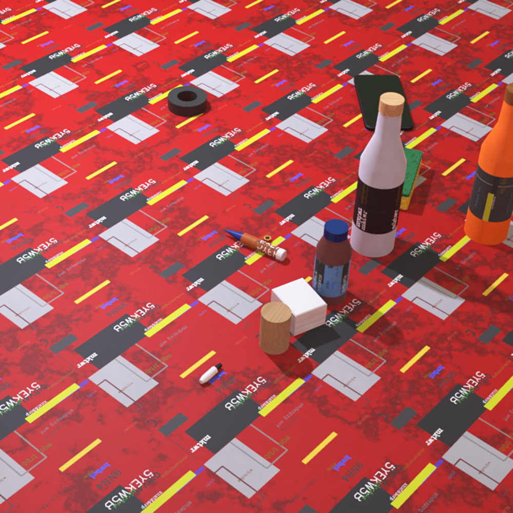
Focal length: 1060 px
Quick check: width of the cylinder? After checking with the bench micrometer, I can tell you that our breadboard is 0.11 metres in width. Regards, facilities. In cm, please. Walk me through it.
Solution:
Depth: about 125.7 cm
Endpoints: (260, 327), (290, 328)
Apparent size = sqrt((290 - 260)^2 + (328 - 327)^2) = 30 px
Real size = depth * apparent size / focal length = 125.7 * 30 / 1060 = 3.6 cm
